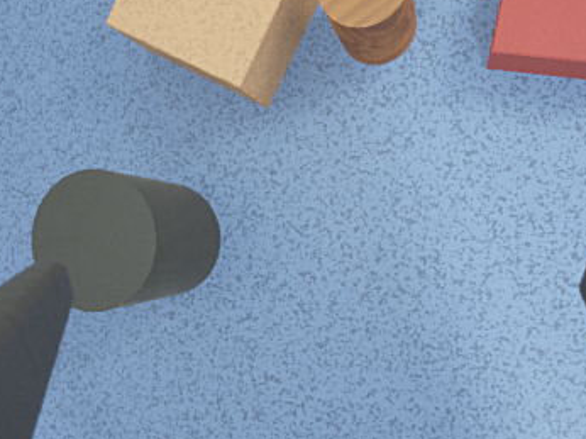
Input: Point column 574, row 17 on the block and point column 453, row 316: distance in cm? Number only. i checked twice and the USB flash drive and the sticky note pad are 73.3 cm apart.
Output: 14.1
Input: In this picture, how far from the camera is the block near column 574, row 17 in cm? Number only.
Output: 23.9
